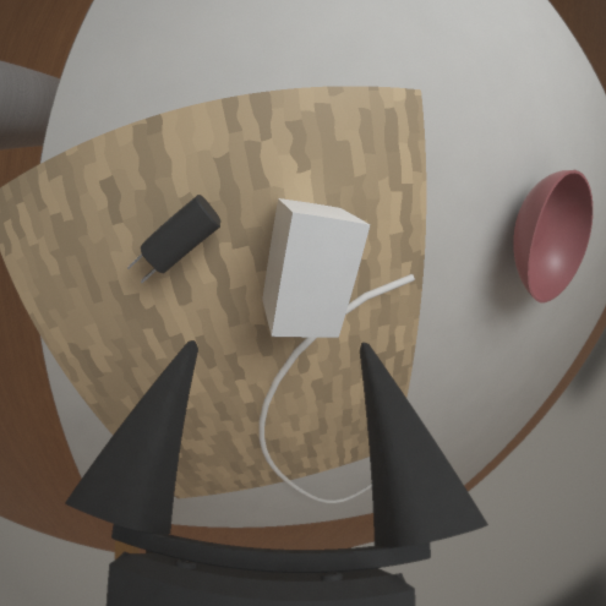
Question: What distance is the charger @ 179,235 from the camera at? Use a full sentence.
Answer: In camera coordinates, the charger @ 179,235 has a depth of 148 millimetres.

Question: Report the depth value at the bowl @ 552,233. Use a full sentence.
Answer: The distance between the lens and the bowl @ 552,233 is 248 millimetres.

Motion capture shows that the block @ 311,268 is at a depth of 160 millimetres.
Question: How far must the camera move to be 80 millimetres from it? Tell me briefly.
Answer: It works out to 80 millimetres.

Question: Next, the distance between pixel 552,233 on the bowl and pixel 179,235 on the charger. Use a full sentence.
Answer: A string stretched from pixel 552,233 on the bowl to pixel 179,235 on the charger would measure 384 millimetres.

